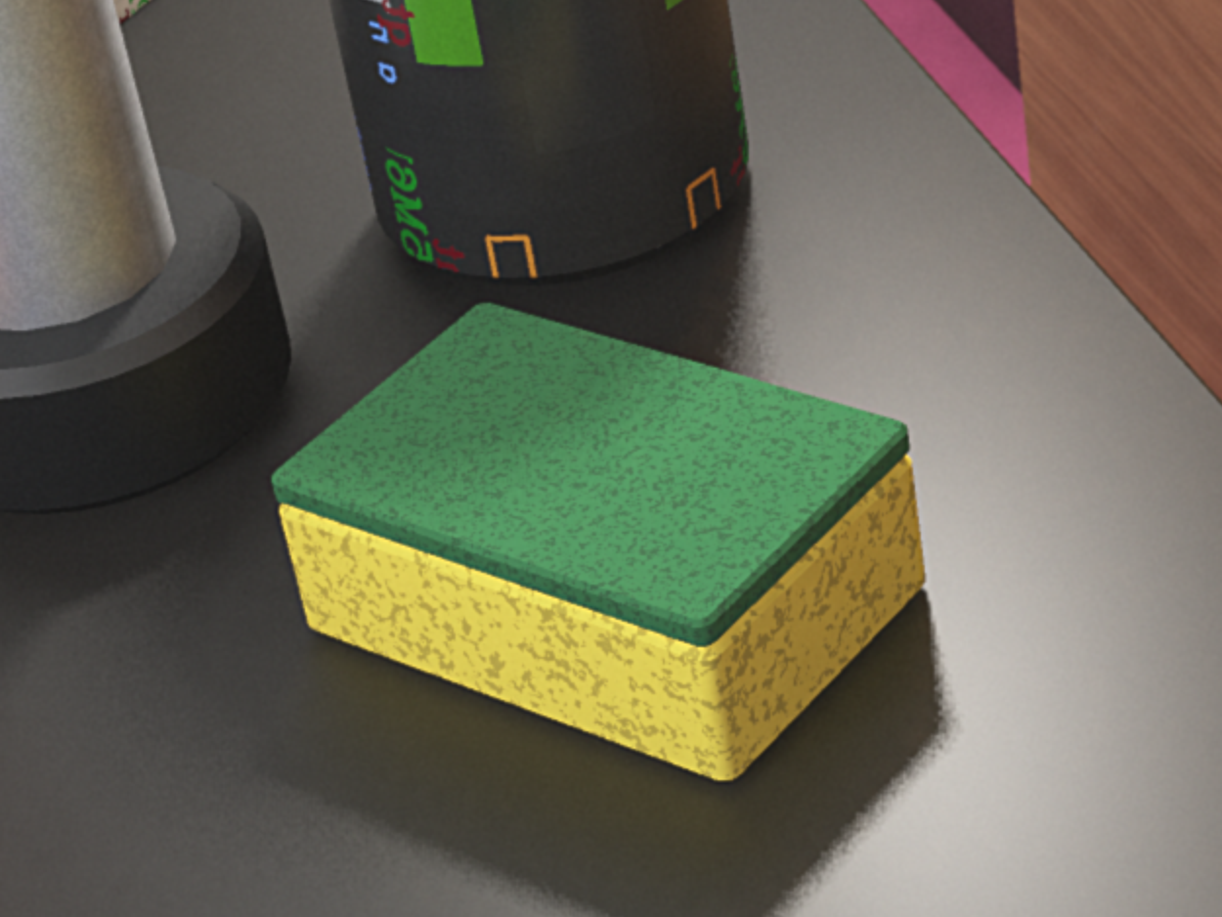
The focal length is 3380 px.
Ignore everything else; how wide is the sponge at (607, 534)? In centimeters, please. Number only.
7.1
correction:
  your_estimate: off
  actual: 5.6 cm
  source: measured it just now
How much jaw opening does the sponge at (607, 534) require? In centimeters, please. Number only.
5.6
